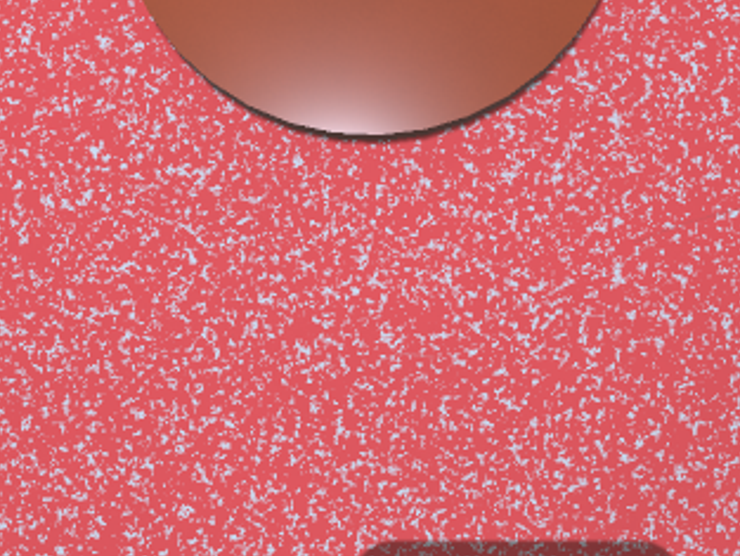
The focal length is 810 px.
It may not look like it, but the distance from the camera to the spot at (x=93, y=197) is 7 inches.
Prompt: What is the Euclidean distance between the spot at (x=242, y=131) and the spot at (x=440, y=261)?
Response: 2 inches

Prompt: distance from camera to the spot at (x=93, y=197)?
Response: 7 inches

